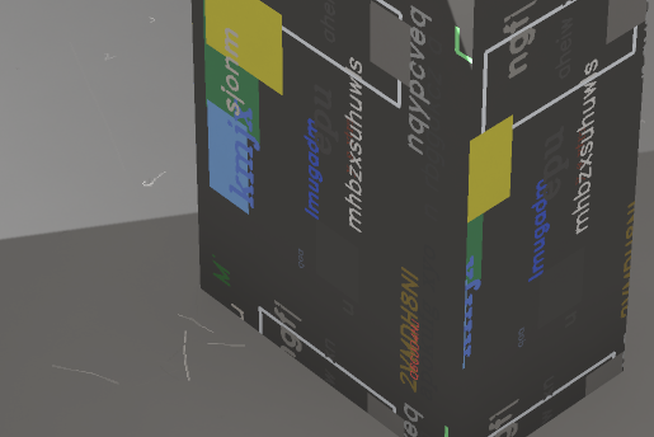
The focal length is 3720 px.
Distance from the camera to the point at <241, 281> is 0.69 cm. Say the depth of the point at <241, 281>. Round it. About 102 cm, going by the photo. Is 0.69 cm a typo?
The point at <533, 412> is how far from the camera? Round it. I'd say 99 cm.
